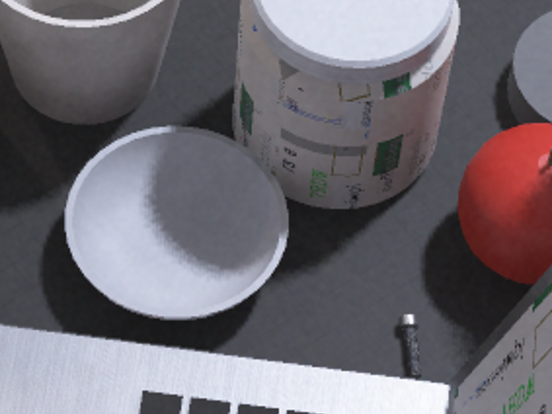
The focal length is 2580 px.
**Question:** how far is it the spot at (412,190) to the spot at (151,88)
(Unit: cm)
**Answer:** 12 cm

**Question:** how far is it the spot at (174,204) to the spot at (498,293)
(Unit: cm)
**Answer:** 13.8 cm

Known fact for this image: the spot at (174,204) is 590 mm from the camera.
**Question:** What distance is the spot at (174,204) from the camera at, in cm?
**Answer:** 59 cm

